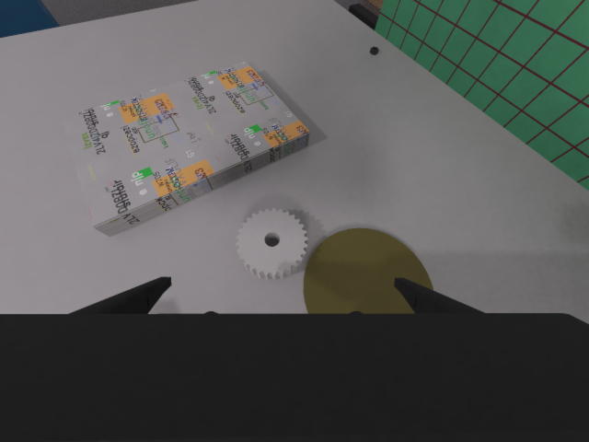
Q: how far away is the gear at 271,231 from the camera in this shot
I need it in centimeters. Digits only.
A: 16.5
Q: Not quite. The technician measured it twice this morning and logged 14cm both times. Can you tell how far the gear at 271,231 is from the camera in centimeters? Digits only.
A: 14
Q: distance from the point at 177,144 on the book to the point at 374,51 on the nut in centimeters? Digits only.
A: 23.6
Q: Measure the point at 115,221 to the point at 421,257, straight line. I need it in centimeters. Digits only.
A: 19.6
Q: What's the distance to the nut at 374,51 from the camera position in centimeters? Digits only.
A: 25.2
